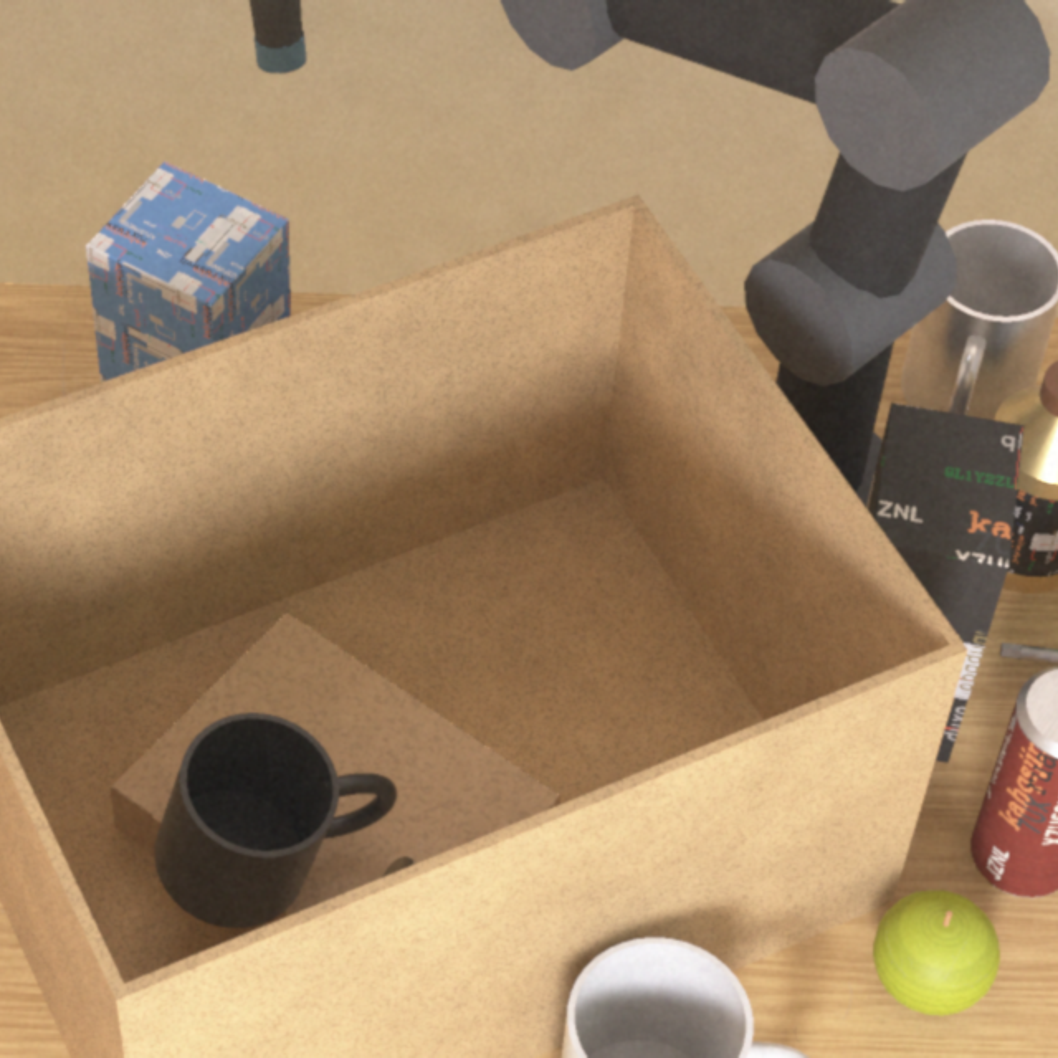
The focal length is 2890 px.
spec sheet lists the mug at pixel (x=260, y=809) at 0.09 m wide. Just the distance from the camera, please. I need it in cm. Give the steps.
Actual size = 9.0 cm (from the question)
Endpoints: (167, 892), (321, 746)
Size in the image = √((321 - 167)² + (892 - 746)²) = 212 px
Distance from the camera = focal length × actual size / size in the image = 2890 × 9.0 / 212 = 122.7 cm
